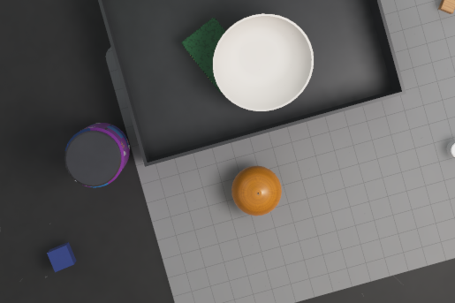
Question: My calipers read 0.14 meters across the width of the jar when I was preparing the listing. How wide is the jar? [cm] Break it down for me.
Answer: True span ≈ 14.0 cm, as given
Answer: 14.0 cm
